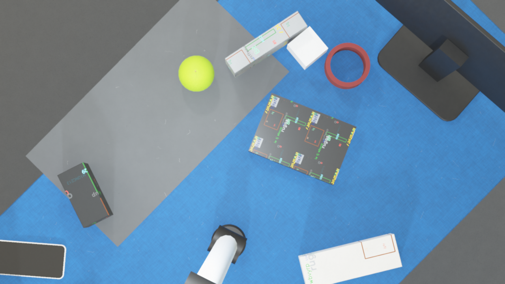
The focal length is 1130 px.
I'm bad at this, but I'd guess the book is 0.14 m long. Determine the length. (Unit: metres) 0.2
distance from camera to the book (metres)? 2.42
